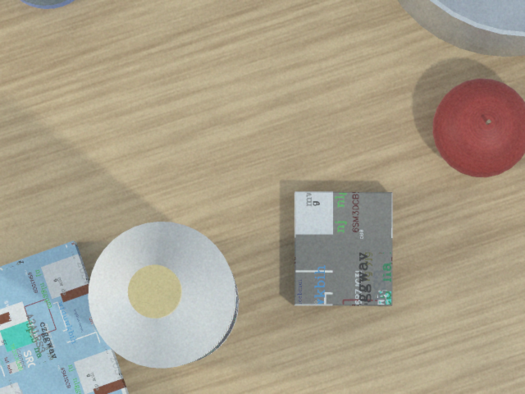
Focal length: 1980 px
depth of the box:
140 centimetres
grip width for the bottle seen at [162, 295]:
9 centimetres
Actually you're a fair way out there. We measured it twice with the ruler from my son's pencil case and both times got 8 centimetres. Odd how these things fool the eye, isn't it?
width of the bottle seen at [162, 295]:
8 centimetres
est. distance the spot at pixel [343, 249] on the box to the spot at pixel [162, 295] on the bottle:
29 centimetres
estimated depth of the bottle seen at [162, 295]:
103 centimetres
